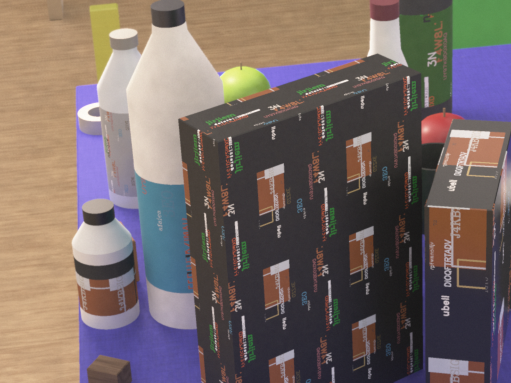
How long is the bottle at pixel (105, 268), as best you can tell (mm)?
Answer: 126
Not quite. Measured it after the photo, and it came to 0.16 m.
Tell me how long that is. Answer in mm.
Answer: 160
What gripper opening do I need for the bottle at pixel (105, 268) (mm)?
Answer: 70
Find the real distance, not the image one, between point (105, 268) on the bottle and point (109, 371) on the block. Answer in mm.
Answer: 145
